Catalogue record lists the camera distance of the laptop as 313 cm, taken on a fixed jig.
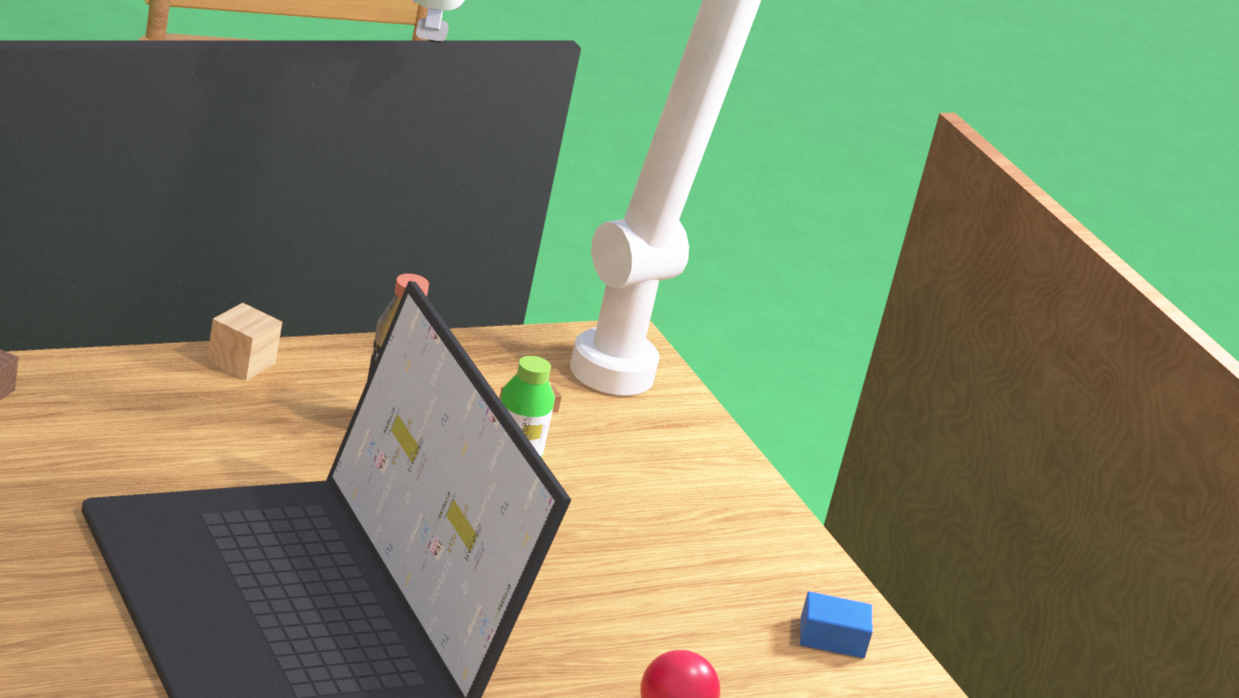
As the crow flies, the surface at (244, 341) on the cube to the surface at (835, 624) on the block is 83 cm.
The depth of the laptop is 313 cm.
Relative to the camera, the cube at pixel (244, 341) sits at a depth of 341 cm.
